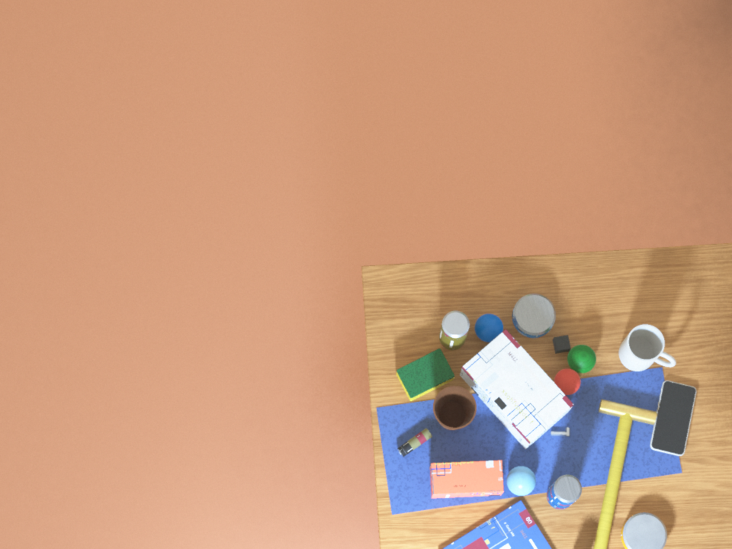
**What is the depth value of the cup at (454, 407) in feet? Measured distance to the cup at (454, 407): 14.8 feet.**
14.8 feet

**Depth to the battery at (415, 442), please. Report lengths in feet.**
14.6 feet

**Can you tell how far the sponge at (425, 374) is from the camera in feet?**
14.7 feet

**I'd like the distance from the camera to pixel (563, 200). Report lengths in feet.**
19.3 feet

